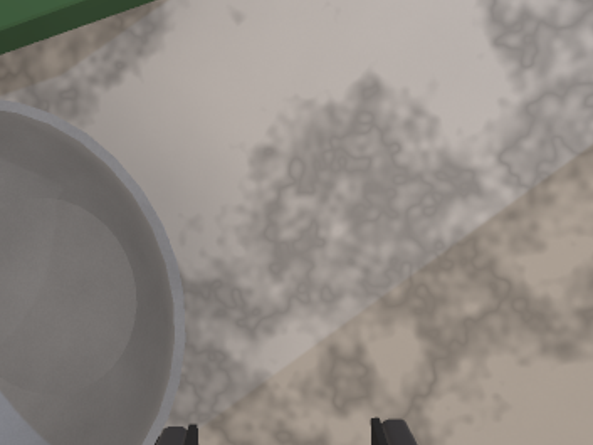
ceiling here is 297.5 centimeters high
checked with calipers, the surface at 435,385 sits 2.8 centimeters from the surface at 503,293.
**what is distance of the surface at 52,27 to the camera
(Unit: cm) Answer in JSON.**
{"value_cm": 17.2}

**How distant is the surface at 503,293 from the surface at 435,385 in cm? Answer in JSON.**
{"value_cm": 2.8}

